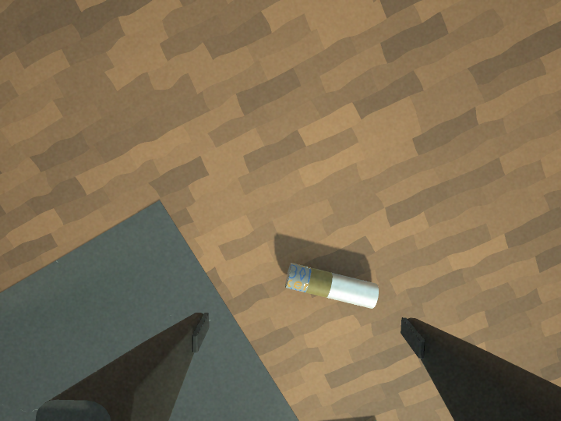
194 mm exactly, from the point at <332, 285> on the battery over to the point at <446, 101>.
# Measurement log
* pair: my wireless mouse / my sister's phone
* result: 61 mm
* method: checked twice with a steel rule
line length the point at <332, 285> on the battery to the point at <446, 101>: 194 mm.
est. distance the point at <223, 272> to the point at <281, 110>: 165 mm.
